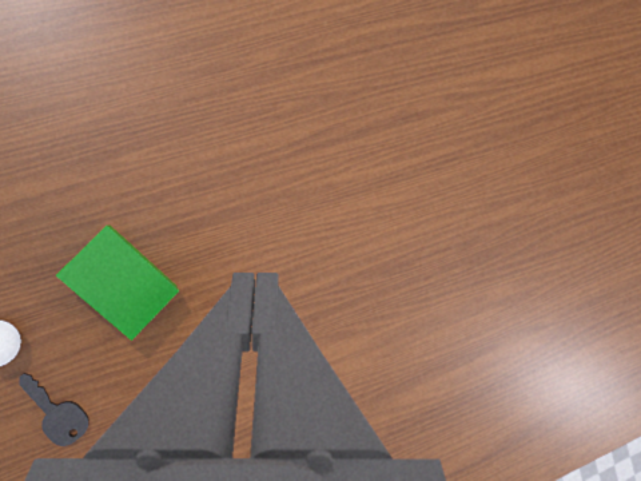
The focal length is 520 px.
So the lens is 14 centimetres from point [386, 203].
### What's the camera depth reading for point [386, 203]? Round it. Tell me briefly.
It's 14 centimetres away.

